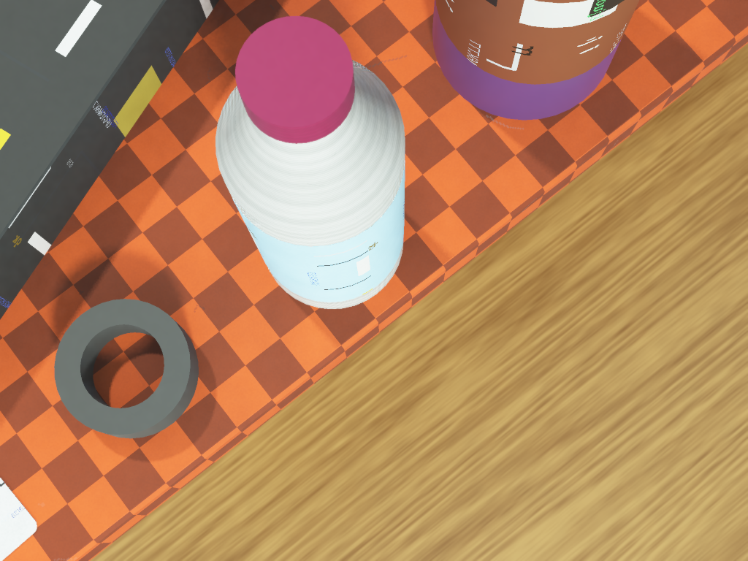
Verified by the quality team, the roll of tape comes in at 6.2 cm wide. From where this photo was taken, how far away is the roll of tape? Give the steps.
Real size = 6.2 cm, as given
Opposite edges: (75, 320), (175, 420)
Size in pixels = √((175 - 75)² + (420 - 320)²) = 141 px
Focal length ≈ 1180 px
Depth = focal length · real size / size in pixels = 1180 · 6.2 / 141 = 51.9 cm
